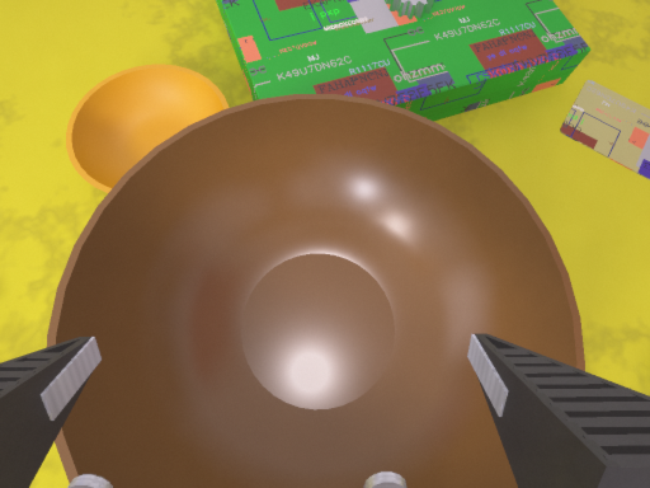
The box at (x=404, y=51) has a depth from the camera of 0.225 meters.
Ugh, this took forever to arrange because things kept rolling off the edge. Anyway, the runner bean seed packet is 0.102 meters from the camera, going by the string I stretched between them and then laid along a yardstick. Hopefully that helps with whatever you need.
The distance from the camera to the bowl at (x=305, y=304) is 0.195 meters.
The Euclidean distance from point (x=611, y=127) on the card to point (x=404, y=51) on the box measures 0.148 meters.
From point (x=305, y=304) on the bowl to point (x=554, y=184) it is 0.17 meters.
